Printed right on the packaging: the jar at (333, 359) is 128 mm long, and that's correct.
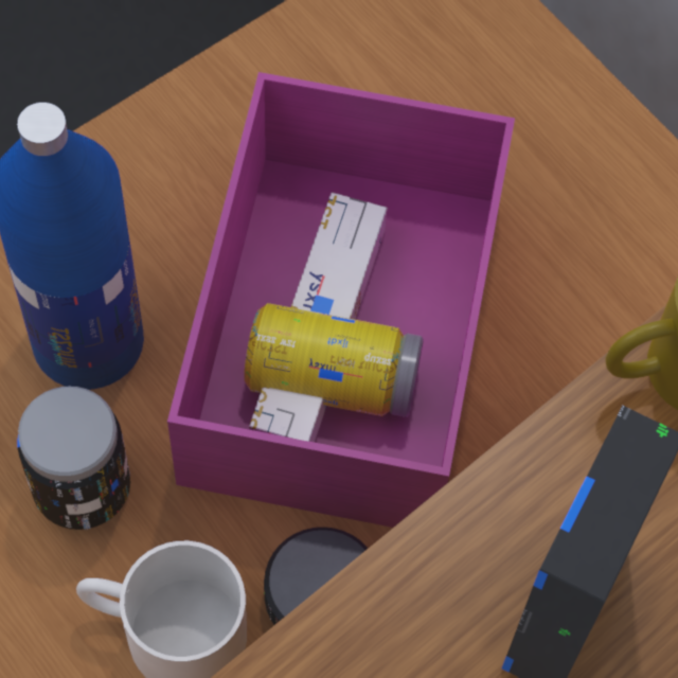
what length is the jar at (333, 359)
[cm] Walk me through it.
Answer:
Real size: about 12.8 cm (as stated)
No estimate is needed, so the answer is 12.8 cm.
